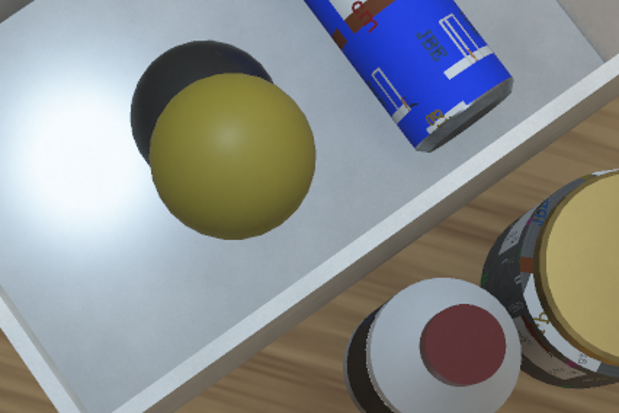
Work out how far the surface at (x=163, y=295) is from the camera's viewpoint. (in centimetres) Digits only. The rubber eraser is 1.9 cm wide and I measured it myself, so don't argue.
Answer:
69.3
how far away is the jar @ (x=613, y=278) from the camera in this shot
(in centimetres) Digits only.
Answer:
61.2
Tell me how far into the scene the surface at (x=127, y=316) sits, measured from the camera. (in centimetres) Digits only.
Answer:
69
